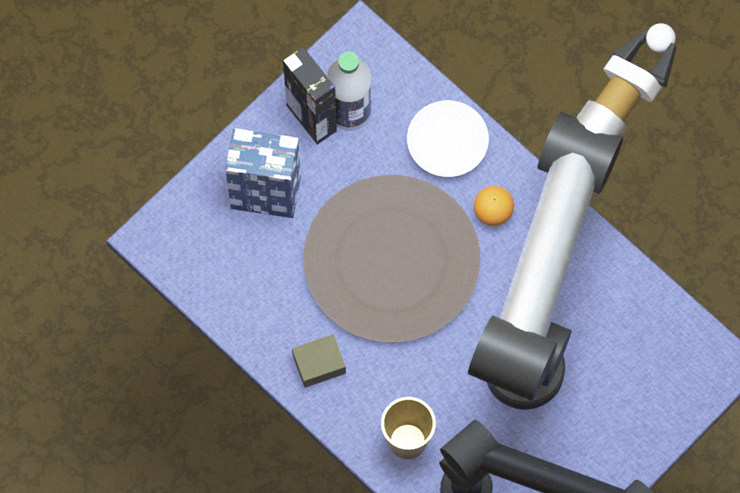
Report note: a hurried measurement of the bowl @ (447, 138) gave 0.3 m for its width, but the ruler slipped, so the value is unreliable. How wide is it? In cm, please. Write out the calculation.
Depth ≈ 477.7 cm
Opposite edges: (407, 138), (488, 138)
Size in pixels = 488 - 407 = 81 px
Focal length ≈ 3120 px
Physical size = depth * size in pixels / focal length = 477.7 * 81 / 3120 = 12.4 cm
